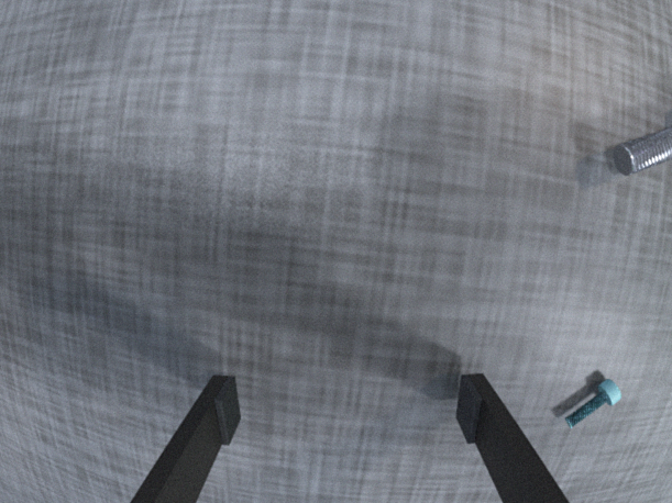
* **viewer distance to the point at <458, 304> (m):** 0.112
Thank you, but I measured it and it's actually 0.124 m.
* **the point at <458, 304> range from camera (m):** 0.124
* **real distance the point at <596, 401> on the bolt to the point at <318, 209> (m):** 0.13
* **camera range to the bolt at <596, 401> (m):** 0.121
